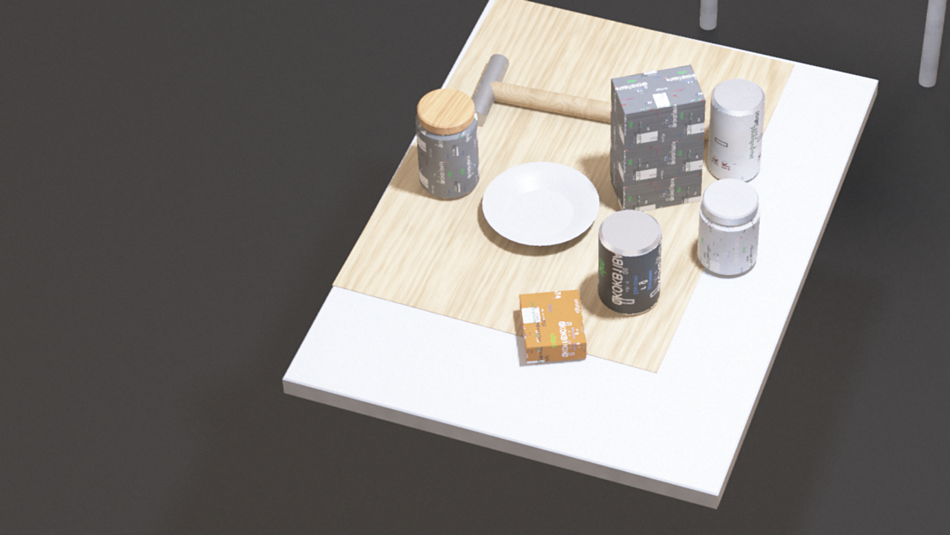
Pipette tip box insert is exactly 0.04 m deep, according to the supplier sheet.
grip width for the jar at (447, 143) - 0.07 m
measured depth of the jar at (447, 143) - 3.21 m
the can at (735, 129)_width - 0.06 m
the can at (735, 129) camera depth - 3.22 m
